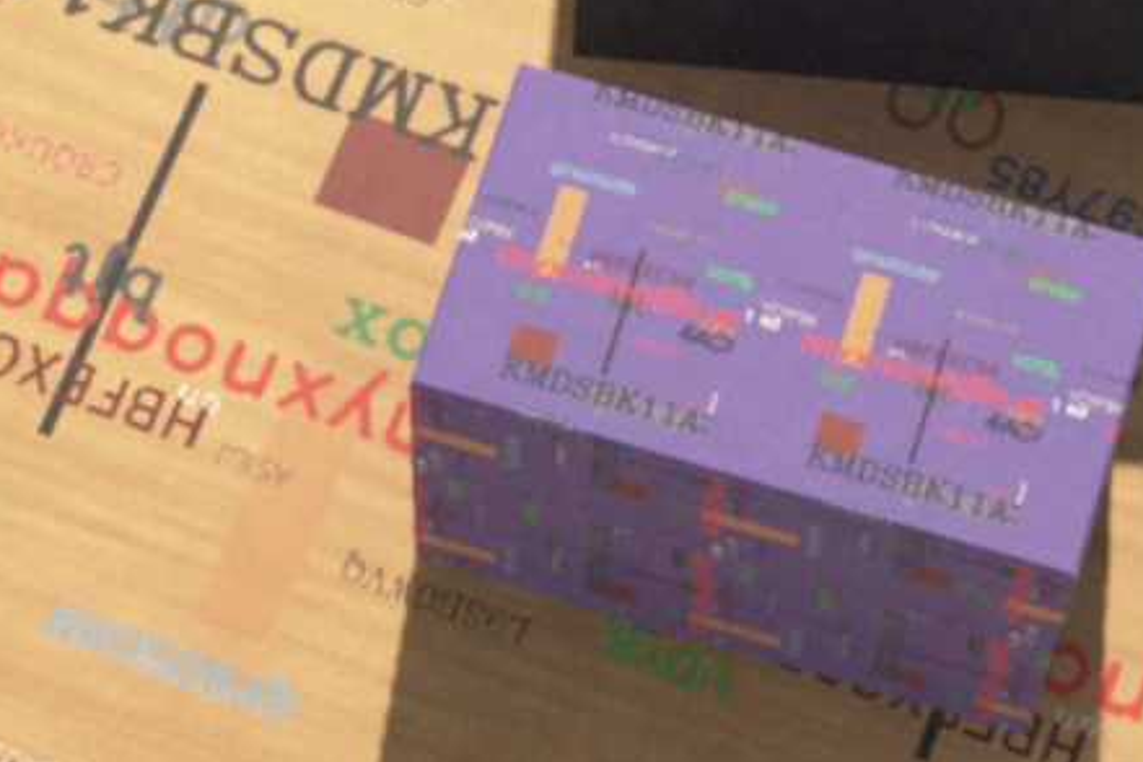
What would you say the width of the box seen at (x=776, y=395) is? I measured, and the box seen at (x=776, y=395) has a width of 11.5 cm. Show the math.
Actual size ~ 11.5 cm (given)
No estimate is needed, so the answer is 11.5 cm.
